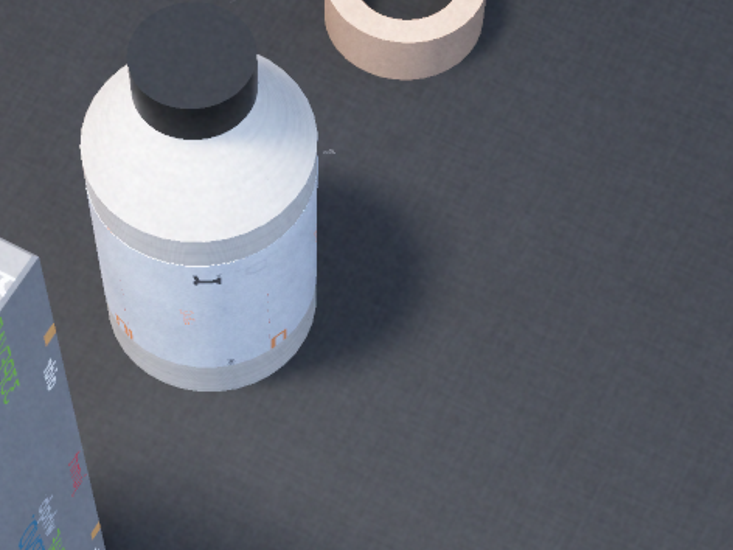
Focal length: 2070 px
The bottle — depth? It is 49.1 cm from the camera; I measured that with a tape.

49.1 cm.

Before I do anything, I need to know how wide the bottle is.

Around 5.6 cm.

